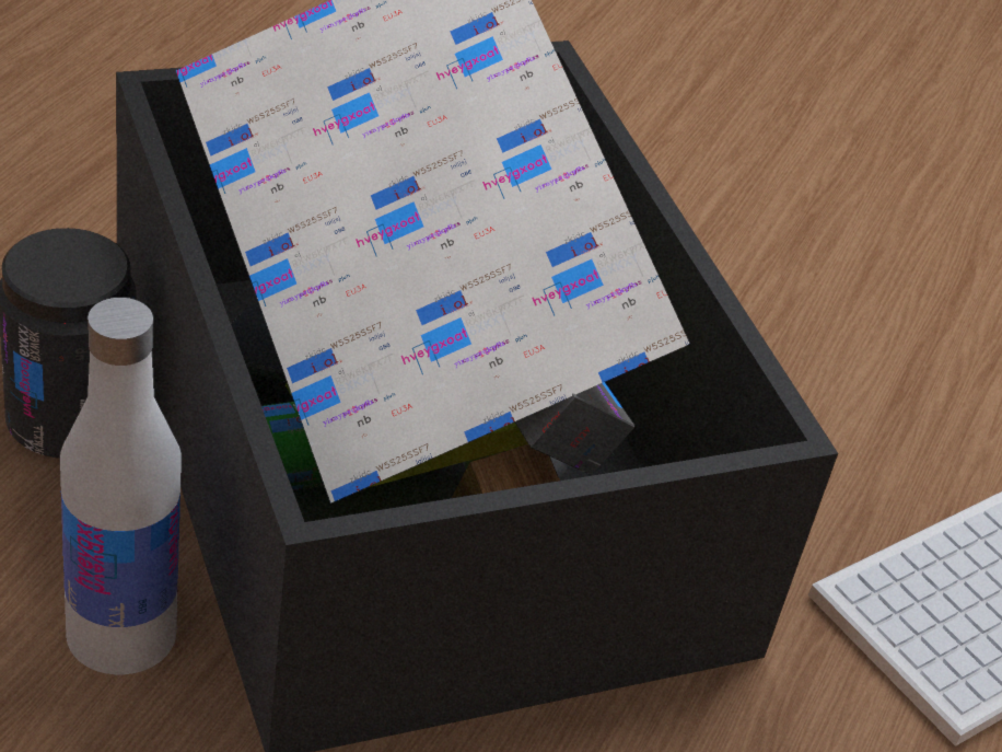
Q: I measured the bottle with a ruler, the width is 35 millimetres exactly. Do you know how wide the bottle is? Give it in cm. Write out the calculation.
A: Real size = 3.5 cm, as given
No estimate is needed, so the answer is 3.5 cm.
